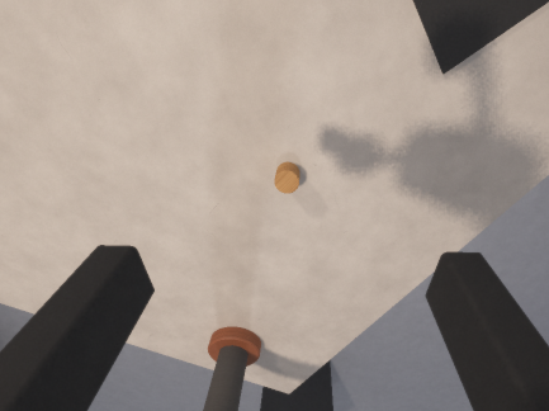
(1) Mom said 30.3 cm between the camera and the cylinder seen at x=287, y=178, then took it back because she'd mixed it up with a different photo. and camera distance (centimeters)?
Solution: 31.1 cm
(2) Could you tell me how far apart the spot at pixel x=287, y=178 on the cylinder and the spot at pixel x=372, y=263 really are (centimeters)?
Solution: 18.1 cm
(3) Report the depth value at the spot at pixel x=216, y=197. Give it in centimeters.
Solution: 36.2 cm
